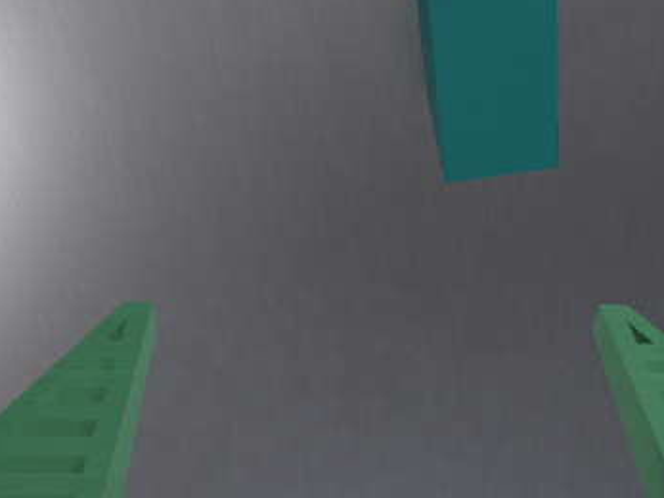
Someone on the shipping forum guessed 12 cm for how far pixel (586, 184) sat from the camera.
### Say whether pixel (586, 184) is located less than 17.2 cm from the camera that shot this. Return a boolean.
False

